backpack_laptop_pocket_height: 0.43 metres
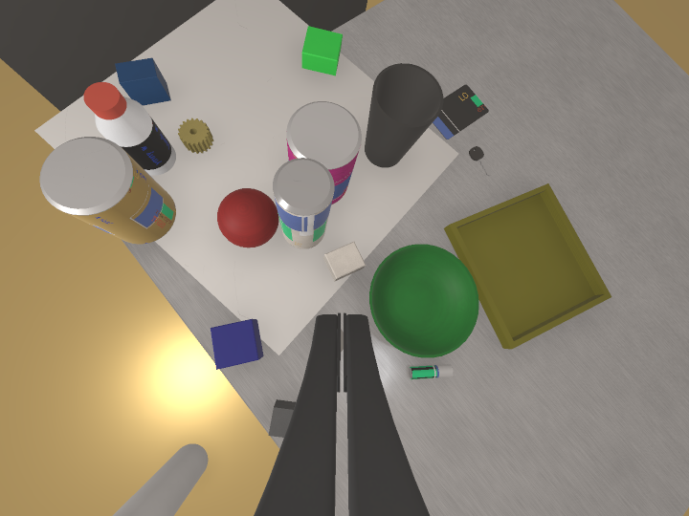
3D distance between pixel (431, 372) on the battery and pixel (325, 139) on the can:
0.28 metres
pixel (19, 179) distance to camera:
0.97 metres
